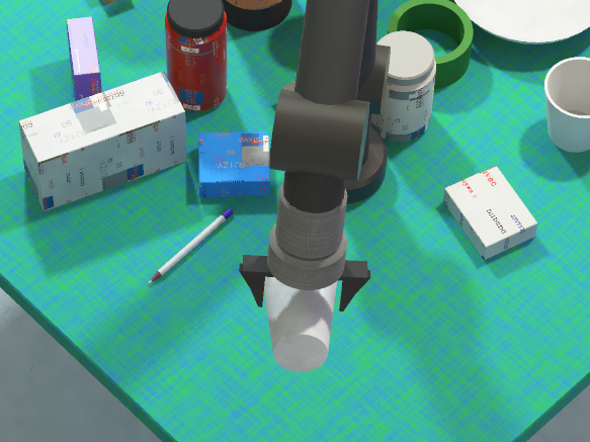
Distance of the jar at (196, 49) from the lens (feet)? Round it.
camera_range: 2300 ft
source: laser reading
It looks closer to 9 ft, so I'd double-check that 2300 ft.
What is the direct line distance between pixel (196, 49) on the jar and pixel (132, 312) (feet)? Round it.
1 ft
